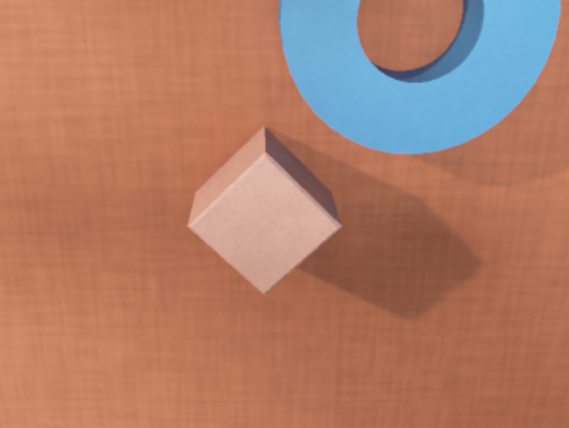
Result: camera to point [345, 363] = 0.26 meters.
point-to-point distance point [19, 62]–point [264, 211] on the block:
0.092 meters
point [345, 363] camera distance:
0.26 meters
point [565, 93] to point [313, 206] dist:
0.094 meters
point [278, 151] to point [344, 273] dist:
0.058 meters
